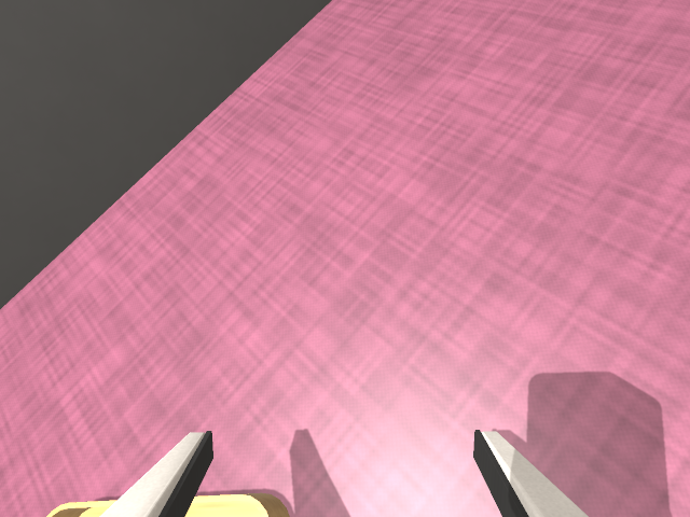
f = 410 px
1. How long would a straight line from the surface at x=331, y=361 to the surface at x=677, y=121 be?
194 millimetres.
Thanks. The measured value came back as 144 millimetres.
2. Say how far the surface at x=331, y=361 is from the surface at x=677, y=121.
144 millimetres.
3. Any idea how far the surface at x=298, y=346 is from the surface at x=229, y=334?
29 millimetres.
